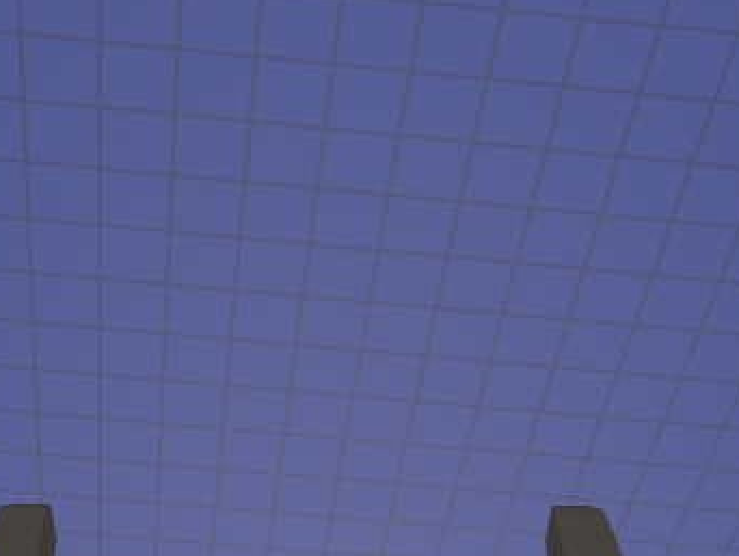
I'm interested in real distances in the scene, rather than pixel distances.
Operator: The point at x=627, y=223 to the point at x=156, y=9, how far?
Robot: About 149 millimeters
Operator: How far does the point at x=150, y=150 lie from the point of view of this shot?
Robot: About 337 millimeters
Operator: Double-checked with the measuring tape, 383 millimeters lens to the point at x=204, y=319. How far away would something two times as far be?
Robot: 766 millimeters
